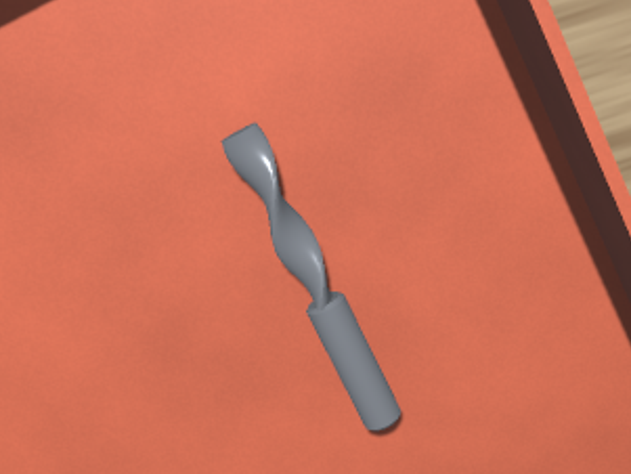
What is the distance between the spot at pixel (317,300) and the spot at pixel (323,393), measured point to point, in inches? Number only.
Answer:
1.1
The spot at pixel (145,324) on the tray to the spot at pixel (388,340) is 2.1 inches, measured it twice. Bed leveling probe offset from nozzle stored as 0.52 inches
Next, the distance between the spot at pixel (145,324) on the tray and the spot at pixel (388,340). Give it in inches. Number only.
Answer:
2.1
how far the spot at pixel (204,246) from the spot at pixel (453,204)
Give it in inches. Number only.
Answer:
2.1
